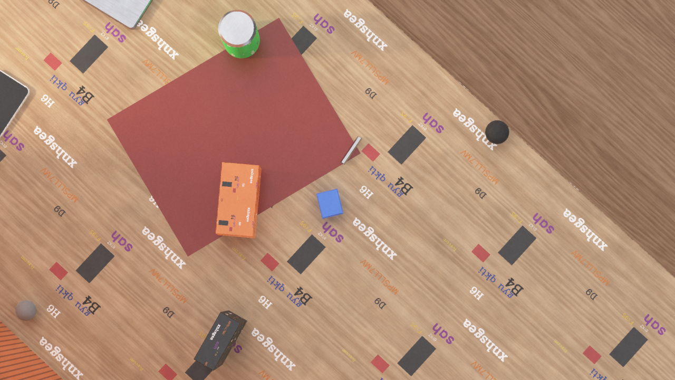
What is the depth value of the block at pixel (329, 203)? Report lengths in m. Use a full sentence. The distance between the lens and the block at pixel (329, 203) is 2.46 m.
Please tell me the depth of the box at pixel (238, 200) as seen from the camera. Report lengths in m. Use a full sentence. The scene depth at the box at pixel (238, 200) is 2.41 m.
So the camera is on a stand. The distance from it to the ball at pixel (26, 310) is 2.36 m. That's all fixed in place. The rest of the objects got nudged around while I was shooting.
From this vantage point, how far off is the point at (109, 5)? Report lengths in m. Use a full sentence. The z-distance from the camera to the point at (109, 5) is 2.42 m.
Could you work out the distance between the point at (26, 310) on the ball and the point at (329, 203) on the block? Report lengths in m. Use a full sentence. The straight-line distance between the point at (26, 310) on the ball and the point at (329, 203) on the block is 0.55 m.
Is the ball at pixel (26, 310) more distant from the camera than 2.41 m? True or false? false
